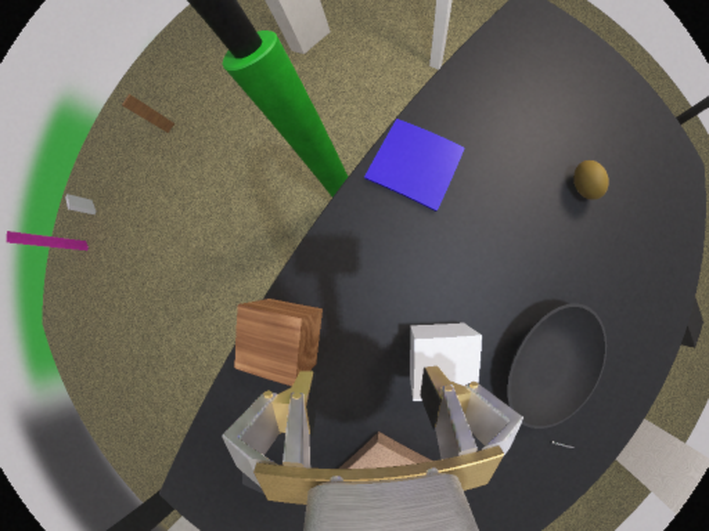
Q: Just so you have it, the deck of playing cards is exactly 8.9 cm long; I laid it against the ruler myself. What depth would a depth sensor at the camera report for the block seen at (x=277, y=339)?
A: 17.9 cm
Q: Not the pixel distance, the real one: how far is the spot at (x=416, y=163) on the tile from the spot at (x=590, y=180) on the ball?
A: 18.4 cm
